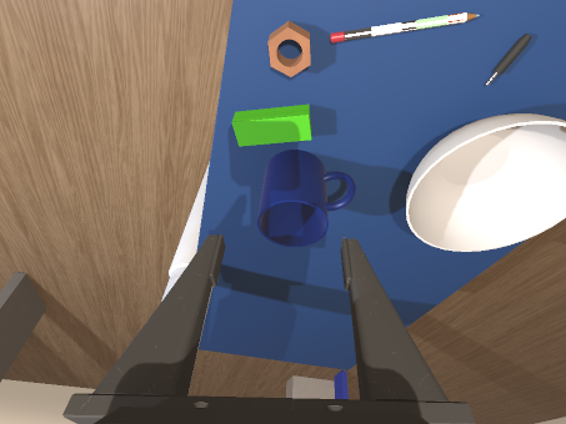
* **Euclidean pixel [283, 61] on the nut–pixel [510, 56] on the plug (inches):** 8.6
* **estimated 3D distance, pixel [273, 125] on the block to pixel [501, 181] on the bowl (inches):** 12.2
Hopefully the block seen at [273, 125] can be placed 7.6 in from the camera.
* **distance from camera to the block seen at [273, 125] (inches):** 13.6
